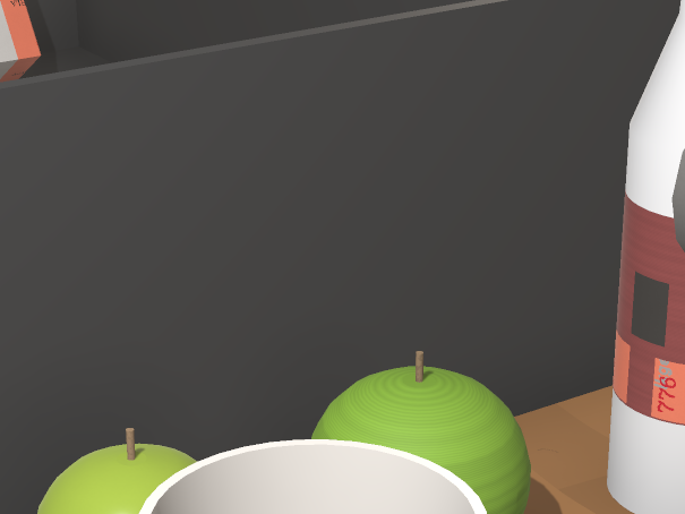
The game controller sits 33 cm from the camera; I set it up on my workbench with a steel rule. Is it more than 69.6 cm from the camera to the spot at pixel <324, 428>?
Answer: nope
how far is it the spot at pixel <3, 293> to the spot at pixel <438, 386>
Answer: The distance is about 14.3 cm.
